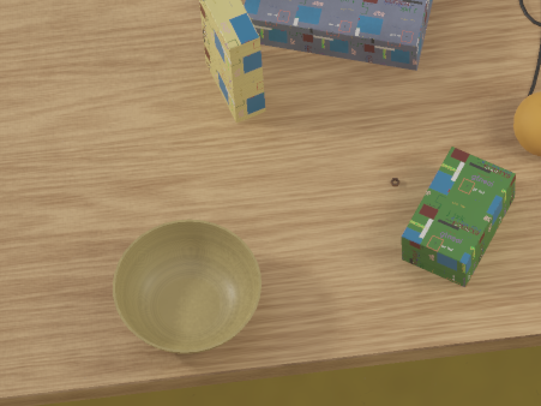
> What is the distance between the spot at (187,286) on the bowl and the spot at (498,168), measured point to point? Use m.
0.39
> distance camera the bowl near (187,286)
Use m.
4.24
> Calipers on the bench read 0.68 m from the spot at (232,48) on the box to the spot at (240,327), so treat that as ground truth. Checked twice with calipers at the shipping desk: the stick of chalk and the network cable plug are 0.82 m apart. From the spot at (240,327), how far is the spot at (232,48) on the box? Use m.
0.68
